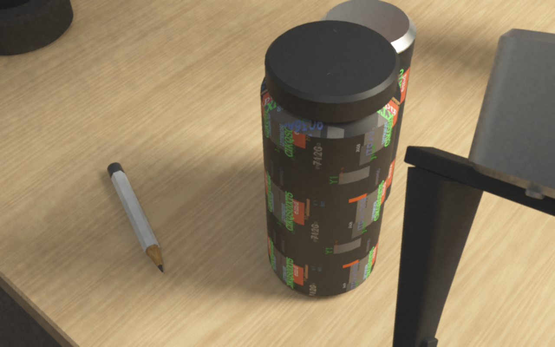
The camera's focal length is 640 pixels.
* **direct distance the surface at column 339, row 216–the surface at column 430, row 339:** 11.6 cm
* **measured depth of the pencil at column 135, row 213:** 41.8 cm
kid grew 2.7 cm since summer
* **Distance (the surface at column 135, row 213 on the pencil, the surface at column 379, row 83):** 20.6 cm
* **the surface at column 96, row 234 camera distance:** 41.8 cm
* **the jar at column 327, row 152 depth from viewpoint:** 29 cm
